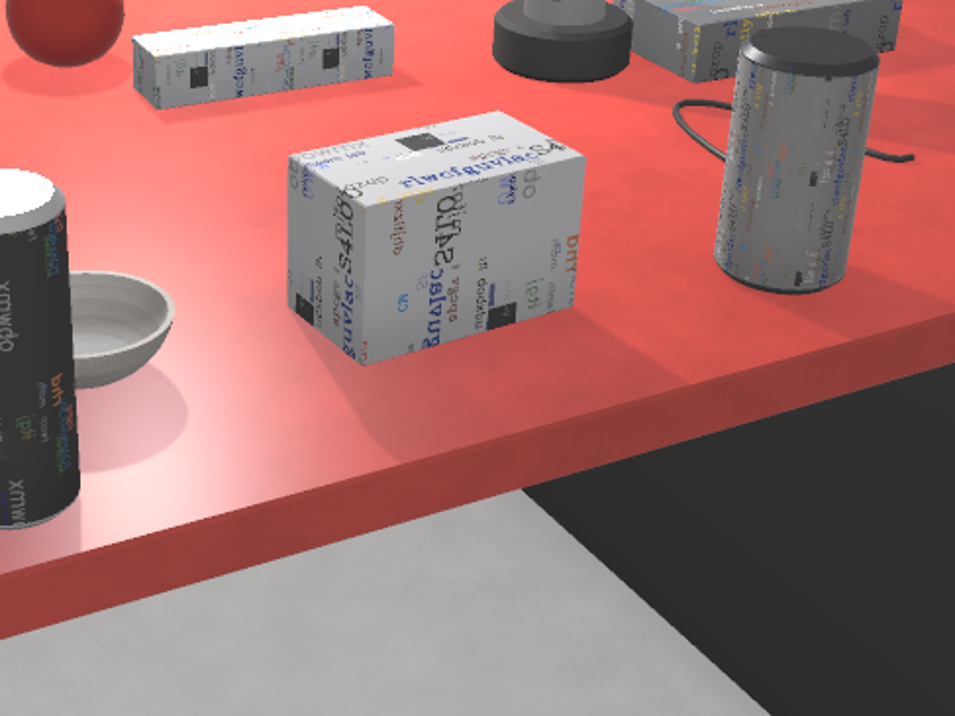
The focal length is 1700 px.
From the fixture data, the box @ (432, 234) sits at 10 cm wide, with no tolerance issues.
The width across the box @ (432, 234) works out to 10 cm.
